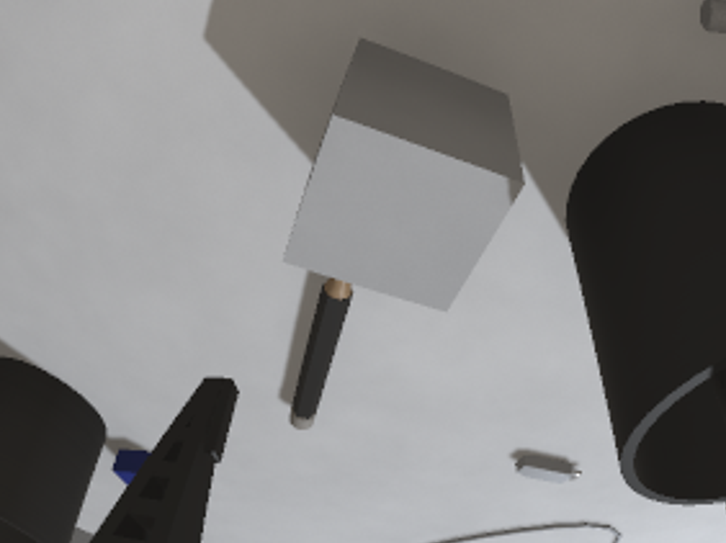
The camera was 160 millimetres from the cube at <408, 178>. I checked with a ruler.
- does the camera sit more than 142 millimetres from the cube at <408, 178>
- yes
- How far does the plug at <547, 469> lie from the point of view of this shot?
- 347 millimetres
